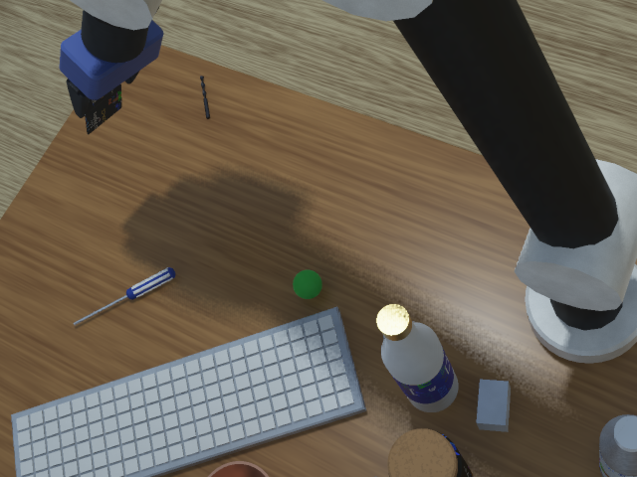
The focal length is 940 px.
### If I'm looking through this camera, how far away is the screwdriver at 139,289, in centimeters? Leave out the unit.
119.5

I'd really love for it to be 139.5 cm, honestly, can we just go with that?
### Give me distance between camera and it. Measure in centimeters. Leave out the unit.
119.5

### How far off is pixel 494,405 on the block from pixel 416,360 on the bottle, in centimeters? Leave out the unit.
14.5

